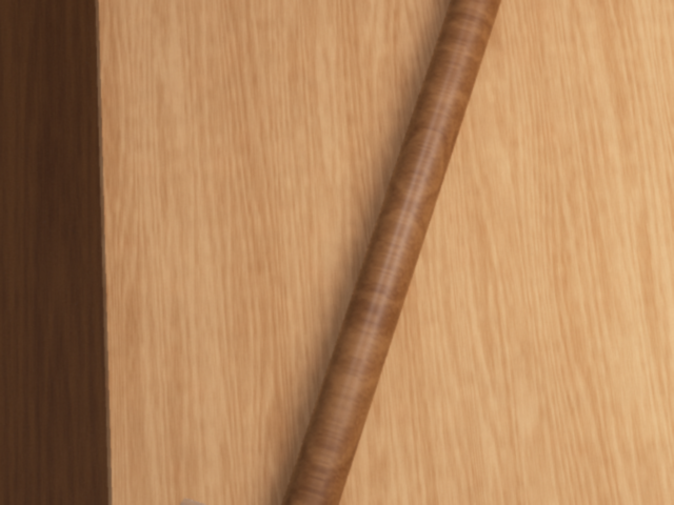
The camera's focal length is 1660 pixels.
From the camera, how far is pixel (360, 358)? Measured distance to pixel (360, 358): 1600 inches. I think there's been a mix-up: it looks like 30.3 inches, not 1600 inches.
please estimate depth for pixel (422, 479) Pixel (422, 479) sits about 30.5 inches away.
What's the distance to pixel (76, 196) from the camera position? 60.2 inches, roughly.
